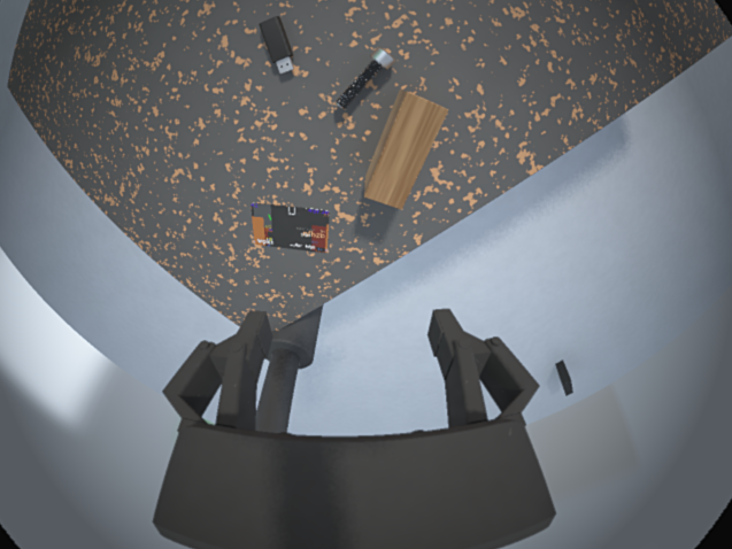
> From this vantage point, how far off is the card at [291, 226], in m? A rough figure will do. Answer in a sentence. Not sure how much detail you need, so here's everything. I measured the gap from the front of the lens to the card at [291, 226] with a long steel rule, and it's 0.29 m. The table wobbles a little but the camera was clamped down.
The z-distance from the camera to the card at [291, 226] is 0.29 m.
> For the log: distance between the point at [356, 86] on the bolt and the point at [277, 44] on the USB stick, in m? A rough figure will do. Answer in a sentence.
The Euclidean distance from the point at [356, 86] on the bolt to the point at [277, 44] on the USB stick measures 0.08 m.
